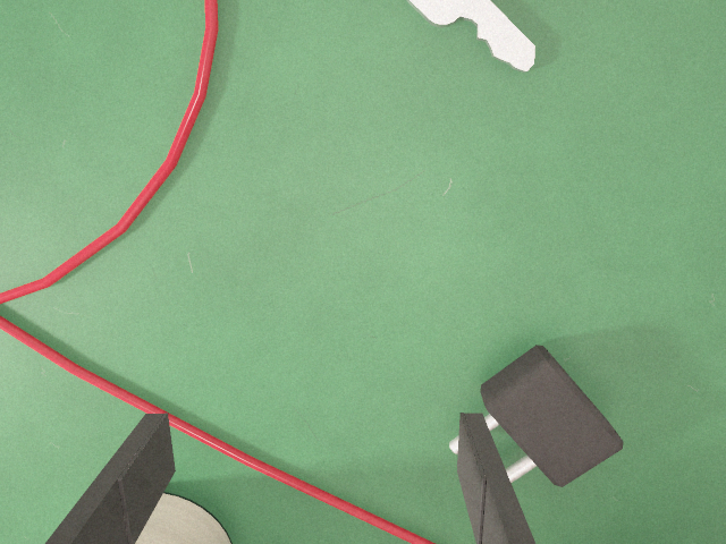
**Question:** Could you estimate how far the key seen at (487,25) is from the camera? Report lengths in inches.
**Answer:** 5.2 in

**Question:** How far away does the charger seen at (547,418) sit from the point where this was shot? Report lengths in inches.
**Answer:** 5.7 in

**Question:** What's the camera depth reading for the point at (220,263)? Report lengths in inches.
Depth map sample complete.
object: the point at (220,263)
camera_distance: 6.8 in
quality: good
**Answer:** 6.8 in

